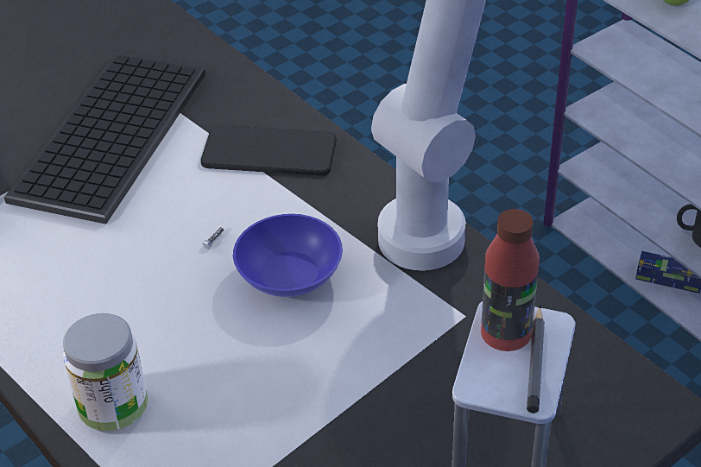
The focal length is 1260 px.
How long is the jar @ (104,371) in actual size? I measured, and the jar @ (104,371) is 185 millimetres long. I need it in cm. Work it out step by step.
Physical span ≈ 18.5 cm (from the question)
There's nothing to calculate: the length is 18.5 cm.
